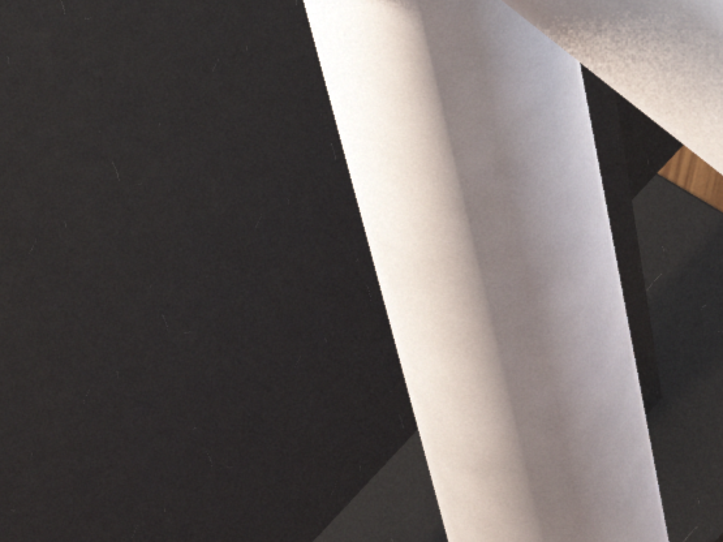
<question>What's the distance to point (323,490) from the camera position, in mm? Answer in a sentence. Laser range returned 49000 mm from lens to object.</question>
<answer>Roughly 1450 mm. The 49000 mm figure must have the wrong number or unit.</answer>
